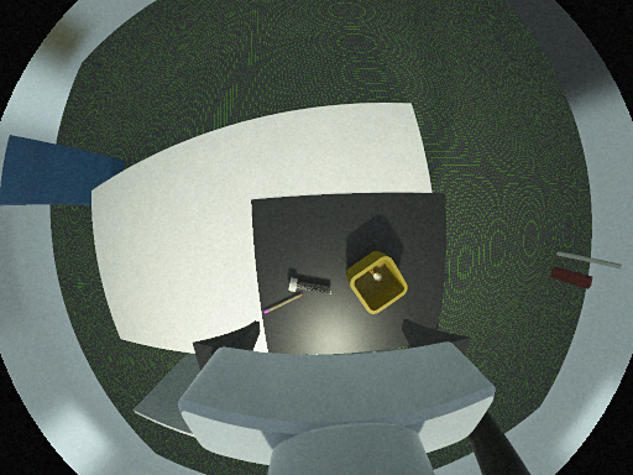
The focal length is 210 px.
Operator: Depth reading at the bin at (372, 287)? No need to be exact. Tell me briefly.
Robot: The camera depth at the bin at (372, 287) is 47 cm.
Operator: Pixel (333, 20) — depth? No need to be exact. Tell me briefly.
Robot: Pixel (333, 20) sits 114 cm from the camera.
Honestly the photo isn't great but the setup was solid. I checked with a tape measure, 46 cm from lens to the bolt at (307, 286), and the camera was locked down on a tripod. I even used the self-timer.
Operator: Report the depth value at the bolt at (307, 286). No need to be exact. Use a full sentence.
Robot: The range from the camera to the bolt at (307, 286) is 46 cm.
